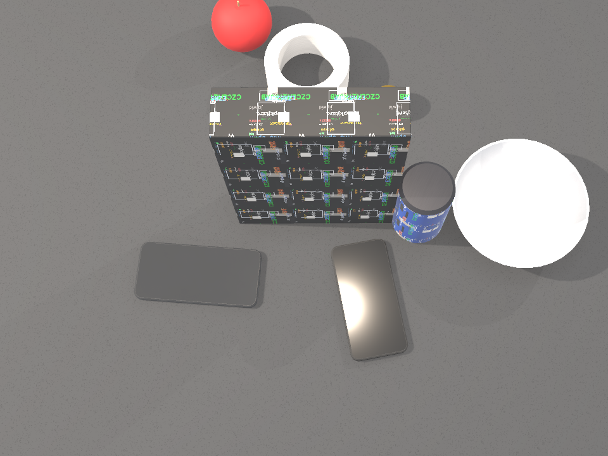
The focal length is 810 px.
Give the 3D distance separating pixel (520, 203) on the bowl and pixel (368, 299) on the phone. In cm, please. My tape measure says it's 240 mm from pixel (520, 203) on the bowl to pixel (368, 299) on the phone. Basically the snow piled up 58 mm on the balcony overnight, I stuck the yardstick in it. 24cm
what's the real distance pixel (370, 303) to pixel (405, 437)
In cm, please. approximately 16.9cm
